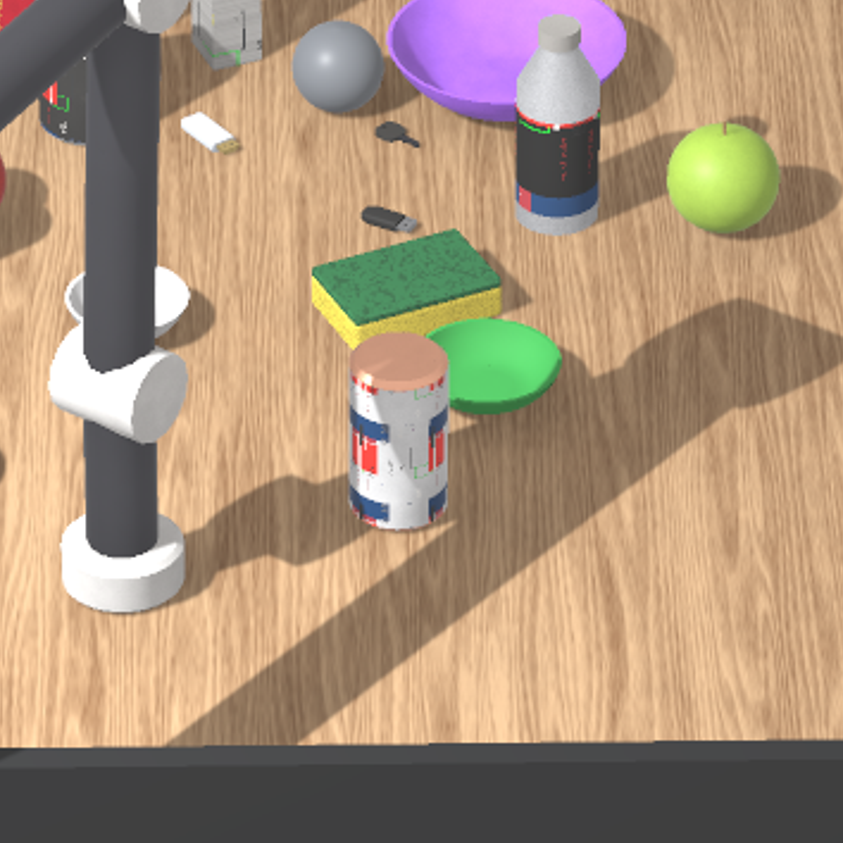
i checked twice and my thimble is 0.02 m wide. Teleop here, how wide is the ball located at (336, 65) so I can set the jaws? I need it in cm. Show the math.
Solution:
Depth ≈ 531.4 cm
Endpoints: (294, 66), (382, 66)
Size in the image = 382 - 294 = 88 px
Focal length ≈ 7380 px
Actual size = depth · size in the image / focal length = 531.4 · 88 / 7380 = 6.3 cm
